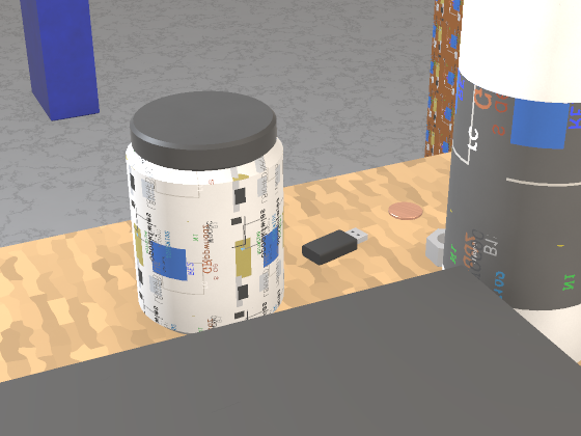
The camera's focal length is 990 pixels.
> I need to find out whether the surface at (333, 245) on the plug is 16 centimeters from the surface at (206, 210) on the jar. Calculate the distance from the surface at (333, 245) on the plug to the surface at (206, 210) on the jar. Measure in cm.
My estimate is 14.1 centimeters.
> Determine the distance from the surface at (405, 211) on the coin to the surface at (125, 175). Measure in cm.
Approximately 196 centimeters.
